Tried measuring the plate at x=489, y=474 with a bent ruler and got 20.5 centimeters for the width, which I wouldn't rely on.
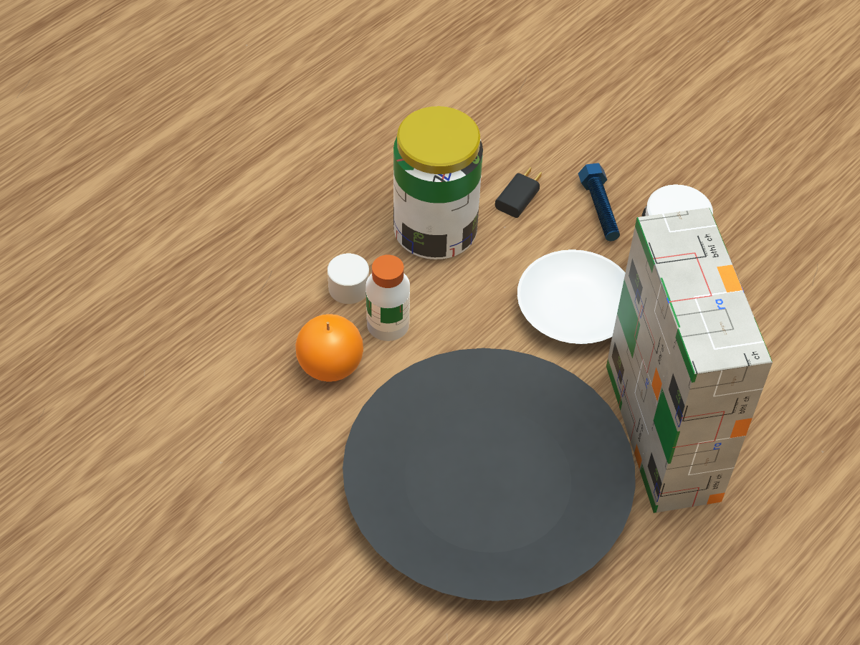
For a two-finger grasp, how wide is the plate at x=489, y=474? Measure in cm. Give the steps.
Distance ≈ 130.1 cm
Edges: (343, 464), (634, 484)
Size in pixels = √((634 − 343)² + (484 − 464)²) = 292 px
Focal length ≈ 1440 px
Actual size = distance × size in pixels ÷ focal length = 130.1 × 292 ÷ 1440 = 26.4 cm
